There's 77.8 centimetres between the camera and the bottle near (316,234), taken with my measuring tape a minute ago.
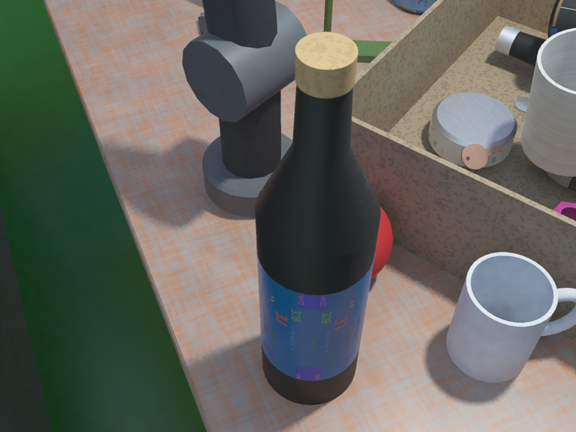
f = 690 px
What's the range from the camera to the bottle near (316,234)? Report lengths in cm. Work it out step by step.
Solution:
Depth = 77.8 cm (your figure)
So the depth is 77.8 cm.
